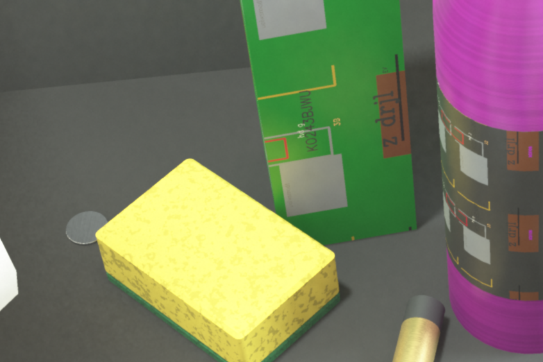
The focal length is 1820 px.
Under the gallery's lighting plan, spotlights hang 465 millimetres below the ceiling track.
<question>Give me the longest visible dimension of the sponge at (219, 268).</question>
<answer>107 millimetres</answer>
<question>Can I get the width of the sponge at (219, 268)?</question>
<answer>73 millimetres</answer>
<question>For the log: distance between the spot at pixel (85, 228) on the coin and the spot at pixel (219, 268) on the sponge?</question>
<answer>103 millimetres</answer>
